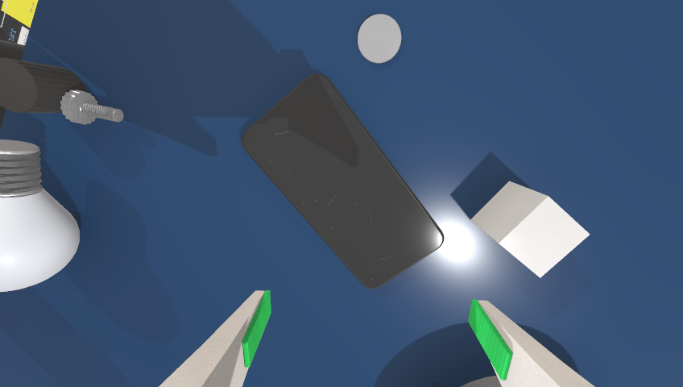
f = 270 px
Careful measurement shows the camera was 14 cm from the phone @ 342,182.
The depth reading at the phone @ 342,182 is 14 cm.
